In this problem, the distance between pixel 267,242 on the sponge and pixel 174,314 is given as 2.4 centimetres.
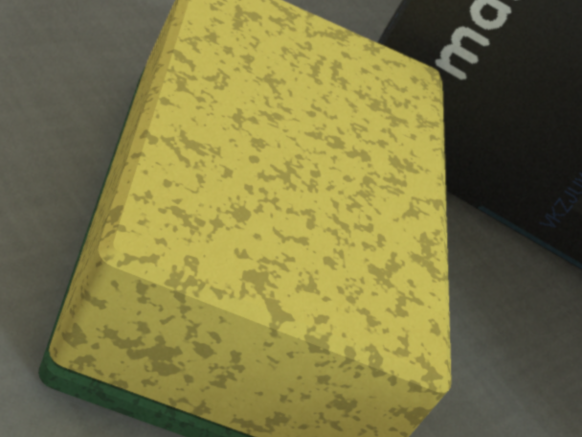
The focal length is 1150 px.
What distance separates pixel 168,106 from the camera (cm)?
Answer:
about 23.5 centimetres
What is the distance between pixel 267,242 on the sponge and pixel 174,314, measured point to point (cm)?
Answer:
2.4 centimetres
